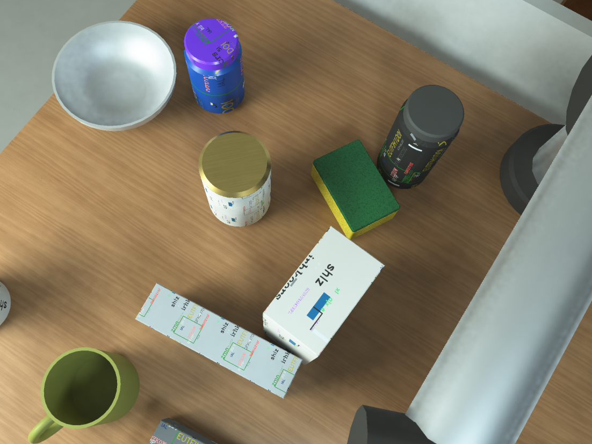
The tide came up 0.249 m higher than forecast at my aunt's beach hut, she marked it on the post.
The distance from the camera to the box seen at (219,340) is 0.523 m.
